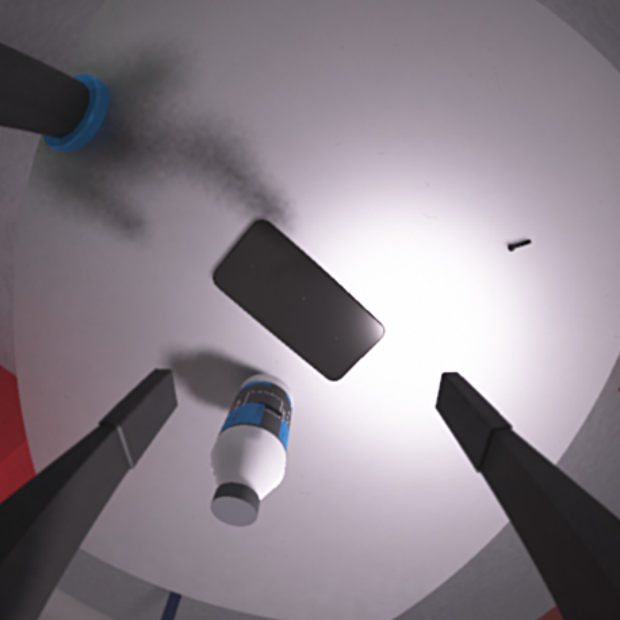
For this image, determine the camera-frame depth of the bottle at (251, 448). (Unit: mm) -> 190 mm
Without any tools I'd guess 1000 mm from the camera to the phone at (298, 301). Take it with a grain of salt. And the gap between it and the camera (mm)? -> 270 mm
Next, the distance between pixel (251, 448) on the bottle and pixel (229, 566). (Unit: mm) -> 399 mm
